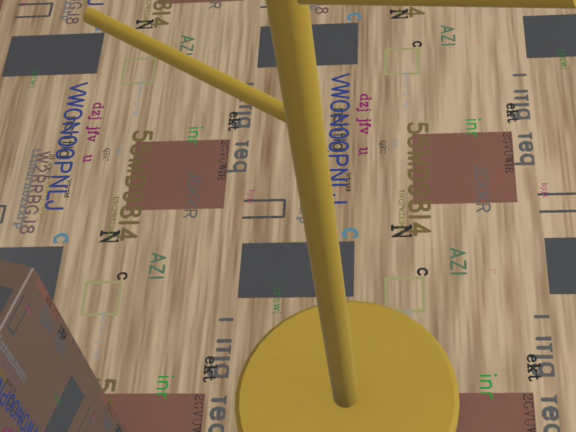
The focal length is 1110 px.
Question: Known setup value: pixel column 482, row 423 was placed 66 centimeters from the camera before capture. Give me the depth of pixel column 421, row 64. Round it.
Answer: The z-distance from the camera to pixel column 421, row 64 is 82 centimeters.

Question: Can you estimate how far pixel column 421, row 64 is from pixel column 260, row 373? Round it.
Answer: The straight-line distance between pixel column 260, row 373 and pixel column 421, row 64 is 28 centimeters.

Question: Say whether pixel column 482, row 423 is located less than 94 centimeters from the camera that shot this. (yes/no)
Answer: Yes

